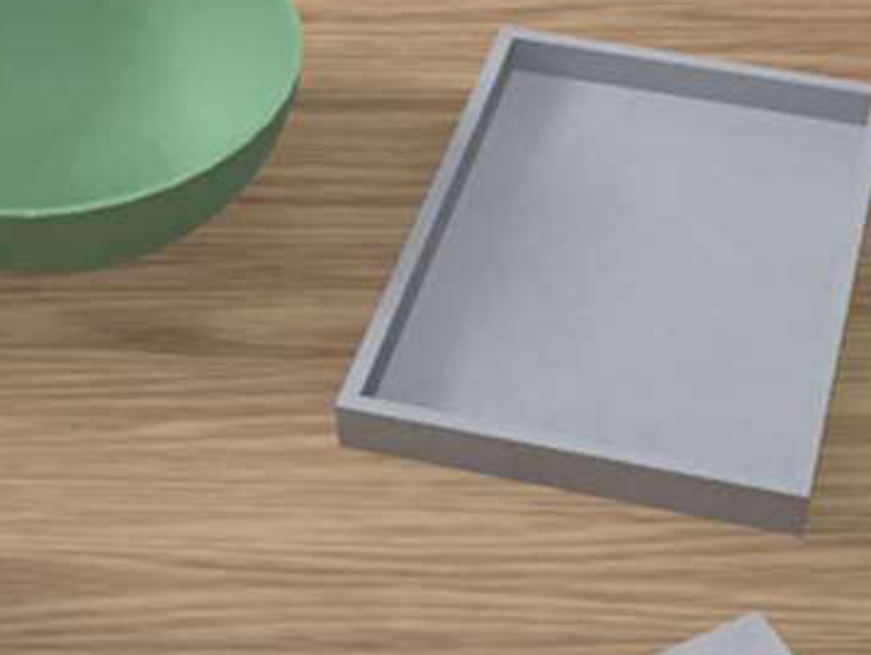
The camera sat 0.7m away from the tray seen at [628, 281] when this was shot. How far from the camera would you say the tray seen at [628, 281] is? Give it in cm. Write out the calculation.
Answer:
Distance ≈ 70.0 cm (from the question)
There's nothing to calculate: the depth is 70.0 cm.
